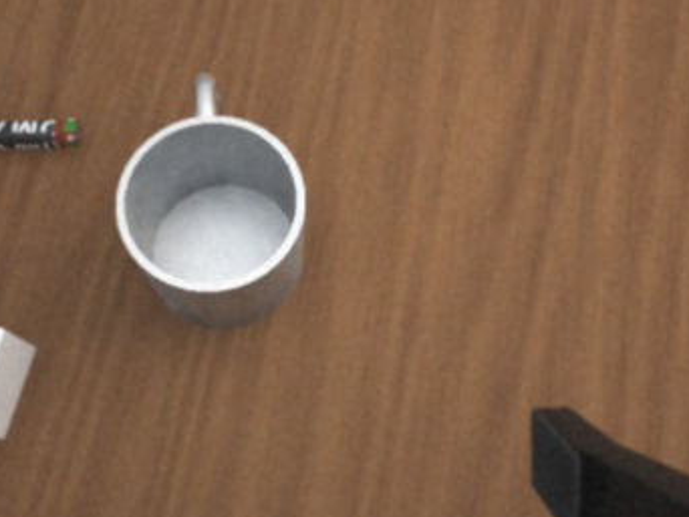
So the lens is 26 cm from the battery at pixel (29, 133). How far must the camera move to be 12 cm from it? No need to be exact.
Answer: It works out to 14 cm.
